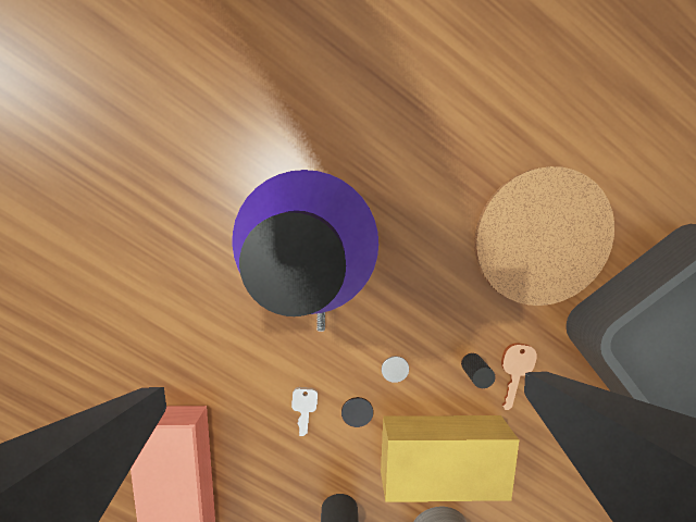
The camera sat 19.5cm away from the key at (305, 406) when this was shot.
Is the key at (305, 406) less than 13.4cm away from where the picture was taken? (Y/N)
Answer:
N
